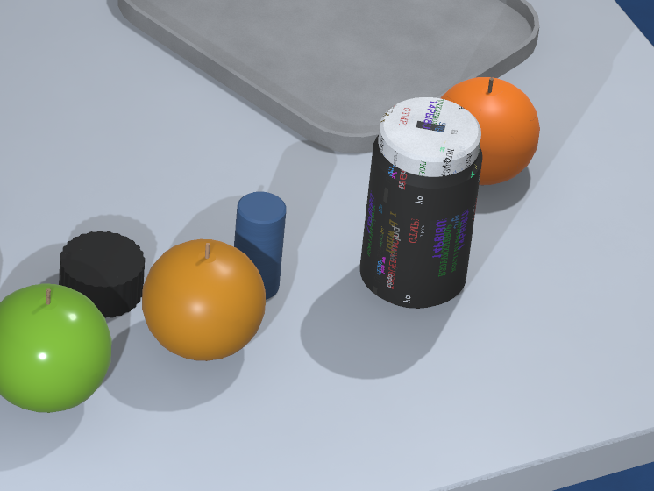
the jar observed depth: 7.7 feet
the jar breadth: 0.2 feet
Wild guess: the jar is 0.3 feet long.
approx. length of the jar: 0.4 feet
